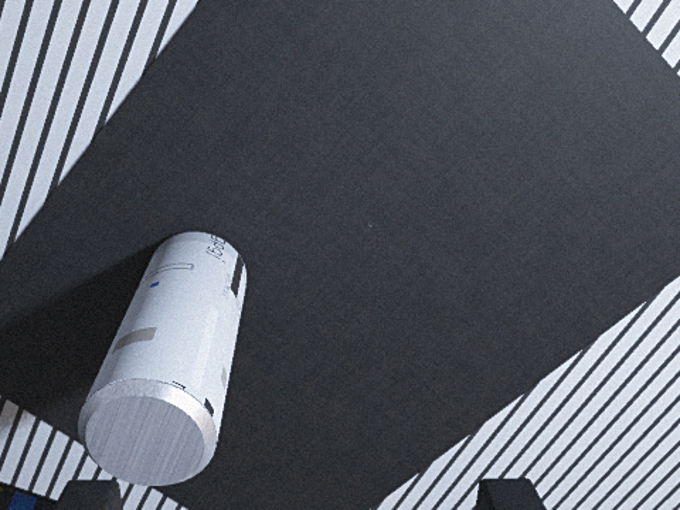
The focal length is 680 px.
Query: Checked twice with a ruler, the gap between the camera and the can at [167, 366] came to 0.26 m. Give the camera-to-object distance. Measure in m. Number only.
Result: 0.26
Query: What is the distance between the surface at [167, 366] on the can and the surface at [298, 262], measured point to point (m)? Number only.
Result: 0.133
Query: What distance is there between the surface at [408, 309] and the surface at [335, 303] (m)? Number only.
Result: 0.043
